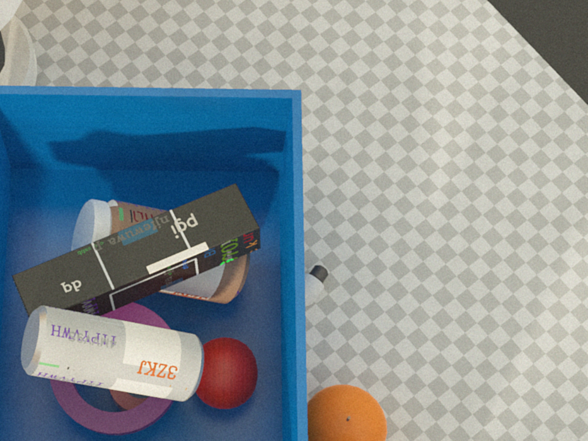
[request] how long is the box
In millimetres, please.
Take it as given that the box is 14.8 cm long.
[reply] 148
